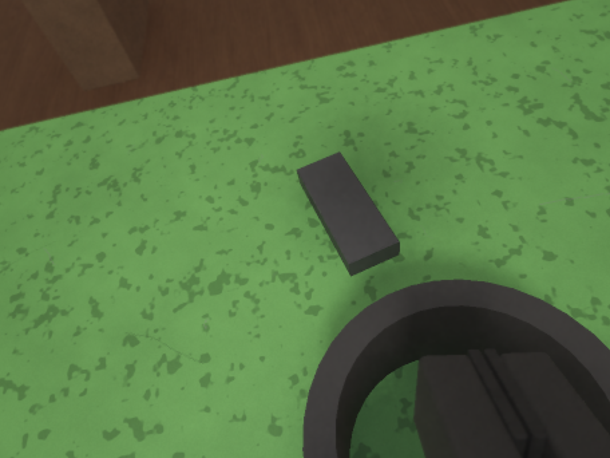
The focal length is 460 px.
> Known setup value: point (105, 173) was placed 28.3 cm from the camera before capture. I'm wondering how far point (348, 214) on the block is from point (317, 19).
151.1 cm
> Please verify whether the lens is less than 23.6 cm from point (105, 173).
No
